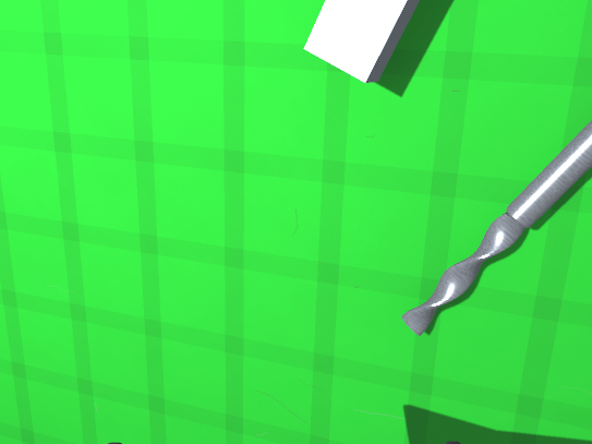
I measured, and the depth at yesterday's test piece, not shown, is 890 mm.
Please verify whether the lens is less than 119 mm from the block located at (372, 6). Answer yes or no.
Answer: No
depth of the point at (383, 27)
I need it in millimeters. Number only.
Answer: 173
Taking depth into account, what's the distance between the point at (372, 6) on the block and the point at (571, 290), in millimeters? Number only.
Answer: 133
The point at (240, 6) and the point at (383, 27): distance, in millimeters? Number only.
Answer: 69
